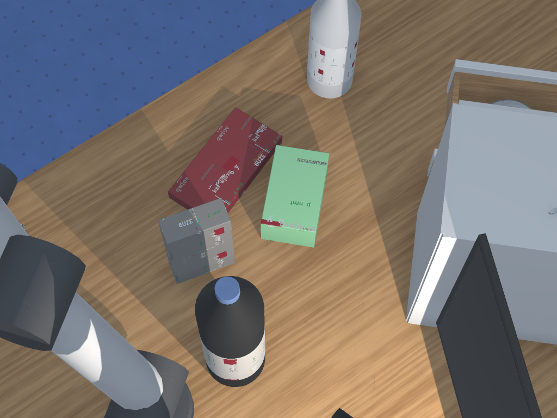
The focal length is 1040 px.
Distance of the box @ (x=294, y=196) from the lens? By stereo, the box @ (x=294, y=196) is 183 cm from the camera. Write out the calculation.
Distance from the camera ≈ 183.0 cm (given)
There's nothing to calculate: the depth is 183.0 cm.
